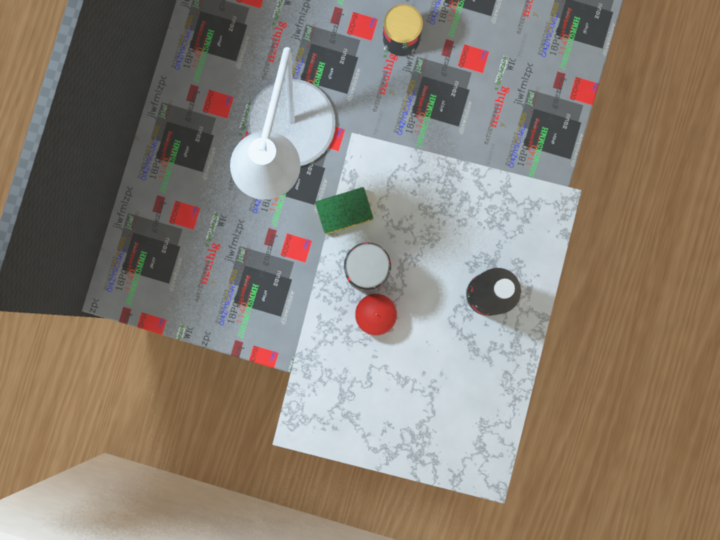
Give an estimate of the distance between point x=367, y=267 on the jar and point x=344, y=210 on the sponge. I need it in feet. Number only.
0.5
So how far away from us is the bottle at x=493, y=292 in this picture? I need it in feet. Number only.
7.1
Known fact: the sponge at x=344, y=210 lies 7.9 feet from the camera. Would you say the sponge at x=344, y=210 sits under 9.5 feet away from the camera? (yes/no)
yes
